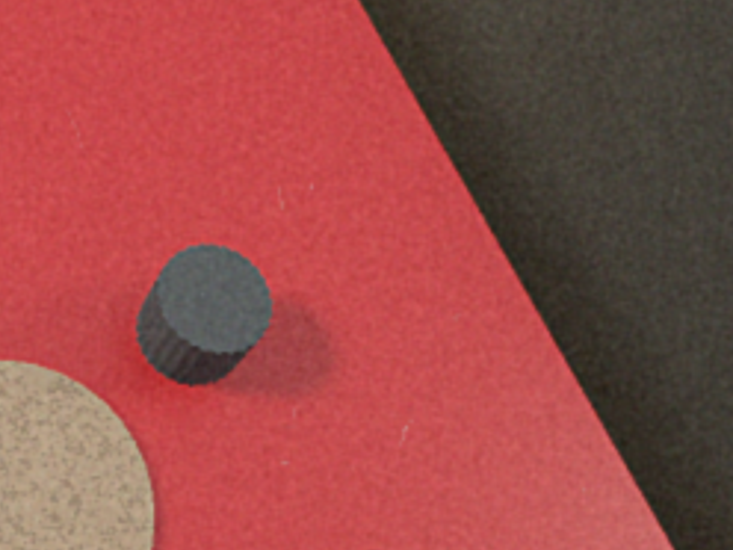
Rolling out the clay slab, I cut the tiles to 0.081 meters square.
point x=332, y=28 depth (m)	0.432
